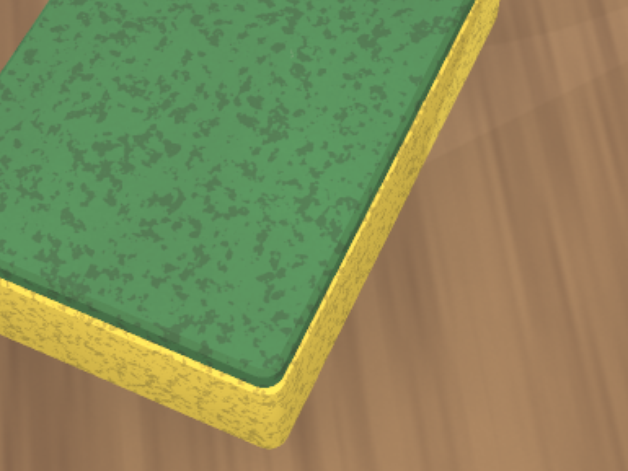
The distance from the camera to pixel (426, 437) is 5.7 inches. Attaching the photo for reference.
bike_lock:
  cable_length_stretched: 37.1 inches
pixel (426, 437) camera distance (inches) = 5.7
